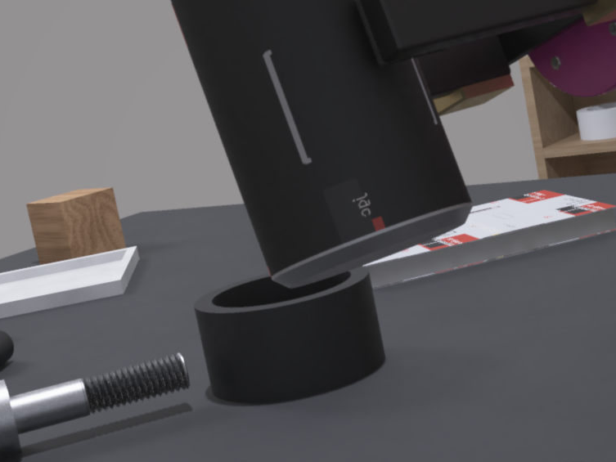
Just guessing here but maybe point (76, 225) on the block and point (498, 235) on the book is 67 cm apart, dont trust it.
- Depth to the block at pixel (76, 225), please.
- Somewhere near 126.5 cm.
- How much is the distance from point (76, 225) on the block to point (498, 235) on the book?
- Roughly 48.6 cm in a straight line.
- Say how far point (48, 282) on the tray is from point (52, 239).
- Just about 11.1 cm.
